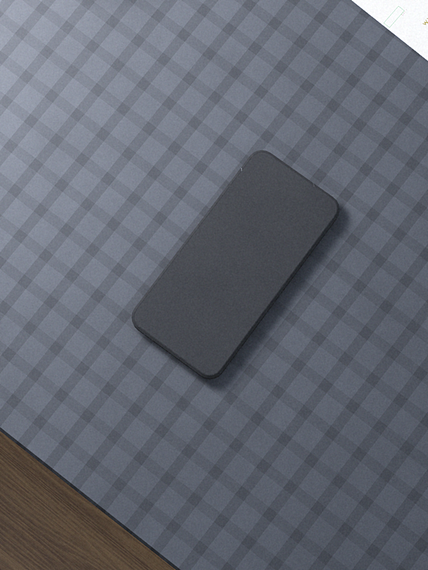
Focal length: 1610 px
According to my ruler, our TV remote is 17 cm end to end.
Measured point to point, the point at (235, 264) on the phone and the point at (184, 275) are 3.4 cm apart.
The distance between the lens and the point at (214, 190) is 105.9 cm.
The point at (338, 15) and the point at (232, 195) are 14.5 cm apart.
